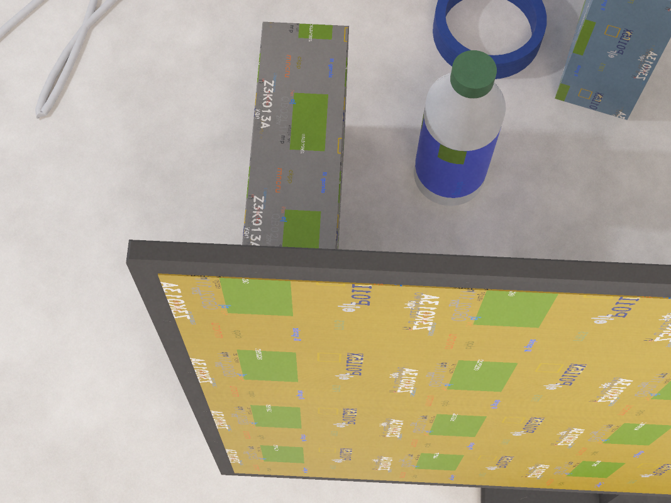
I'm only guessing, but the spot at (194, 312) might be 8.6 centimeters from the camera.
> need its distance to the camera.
Approximately 38.2 centimeters
